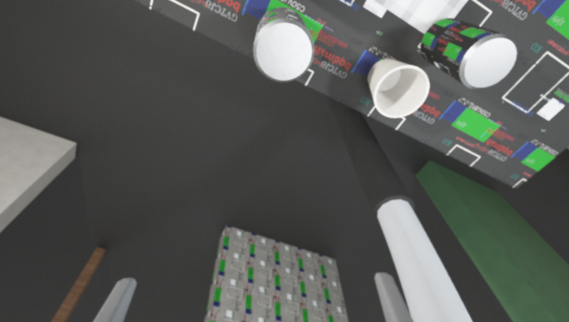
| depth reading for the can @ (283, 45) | 13.5 inches |
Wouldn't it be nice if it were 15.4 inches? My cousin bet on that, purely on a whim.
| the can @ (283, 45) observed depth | 13.5 inches |
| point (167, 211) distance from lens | 68.5 inches |
